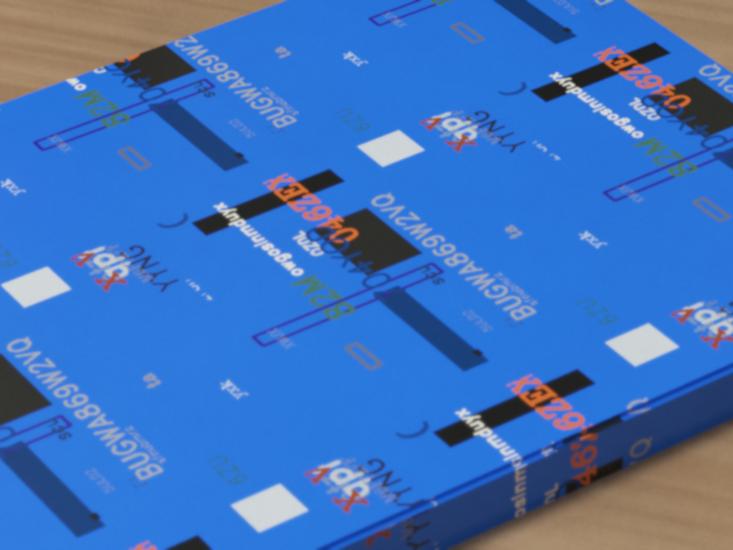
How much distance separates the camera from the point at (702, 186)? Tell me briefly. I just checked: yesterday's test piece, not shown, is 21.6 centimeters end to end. 62.1 centimeters from the camera.
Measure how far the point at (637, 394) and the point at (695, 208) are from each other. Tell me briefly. Estimated: 5.5 centimeters.
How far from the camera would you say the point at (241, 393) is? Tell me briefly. 57.4 centimeters from the camera.
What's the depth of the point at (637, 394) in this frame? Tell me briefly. Roughly 57.1 centimeters from the viewpoint.
